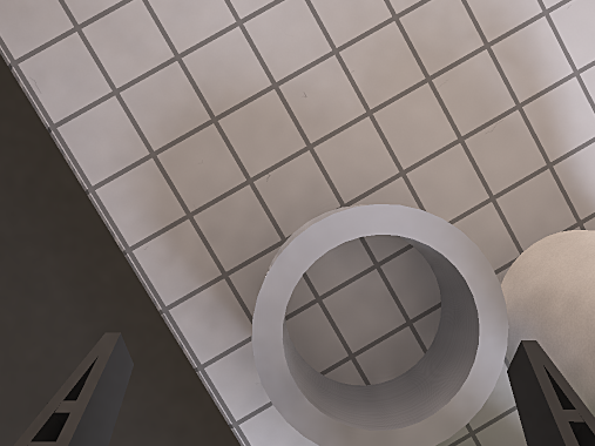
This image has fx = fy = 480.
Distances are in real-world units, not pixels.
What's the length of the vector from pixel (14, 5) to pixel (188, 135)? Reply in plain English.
Between pixel (14, 5) and pixel (188, 135), the distance is 4 inches.
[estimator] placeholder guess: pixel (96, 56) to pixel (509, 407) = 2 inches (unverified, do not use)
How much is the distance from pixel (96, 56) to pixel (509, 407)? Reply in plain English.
Between pixel (96, 56) and pixel (509, 407), the distance is 10 inches.
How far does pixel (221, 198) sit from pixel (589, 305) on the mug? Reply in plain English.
In the real scene, pixel (589, 305) on the mug and pixel (221, 198) are separated by 6 inches, point to point.
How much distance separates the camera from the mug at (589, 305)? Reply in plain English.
Seen from the camera, the mug at (589, 305) lies at a depth of 6 inches.
